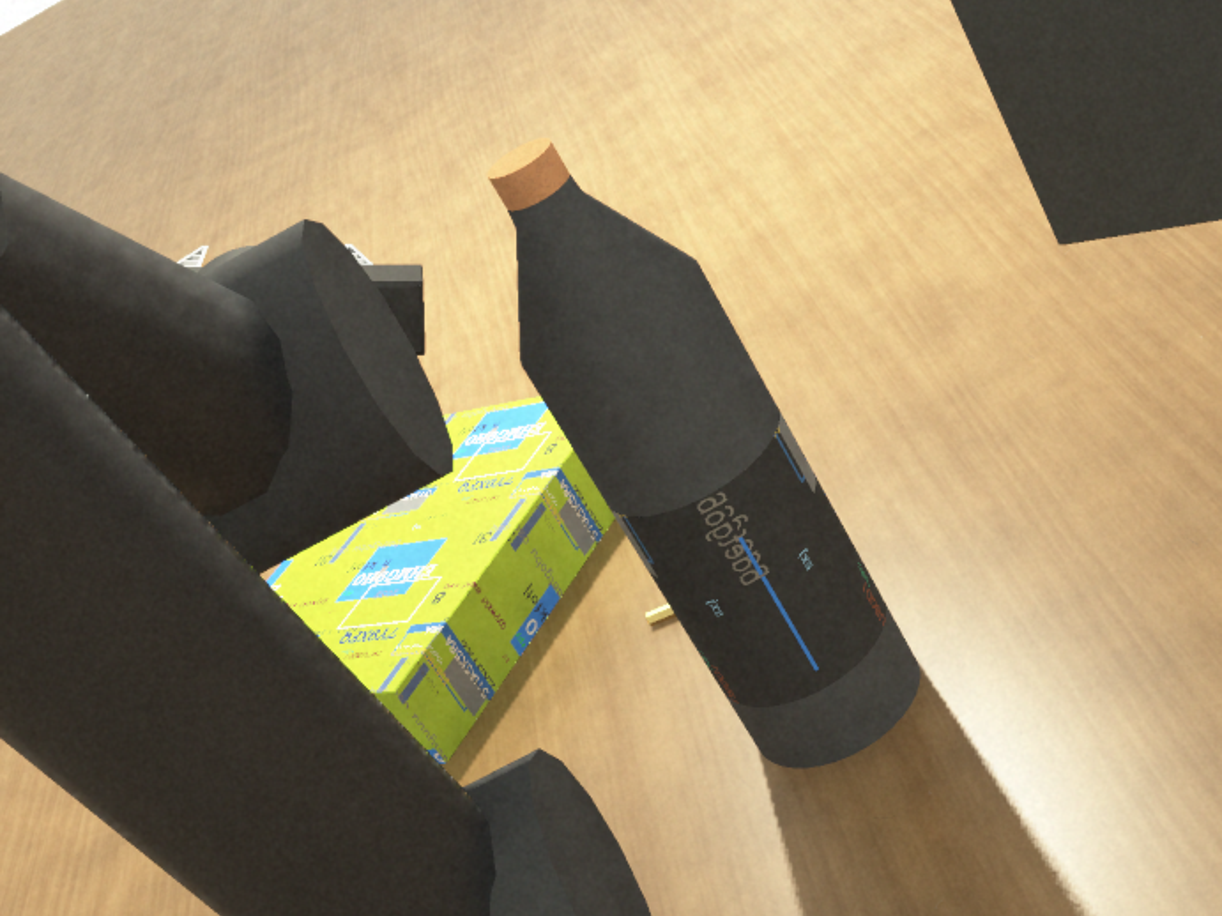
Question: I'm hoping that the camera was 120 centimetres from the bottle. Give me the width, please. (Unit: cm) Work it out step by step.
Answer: Depth ≈ 84.1 cm
Edge pixels: (604, 501), (771, 397)
Size in pixels = sqrt((771 - 604)^2 + (501 - 397)^2) = 197 px
Focal length ≈ 1930 px
True size = depth * size in pixels / focal length = 84.1 * 197 / 1930 = 8.6 cm
